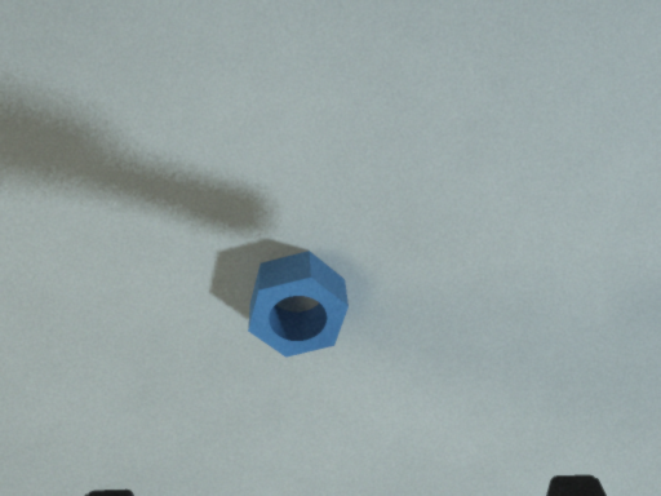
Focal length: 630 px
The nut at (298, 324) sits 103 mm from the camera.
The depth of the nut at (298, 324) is 103 mm.
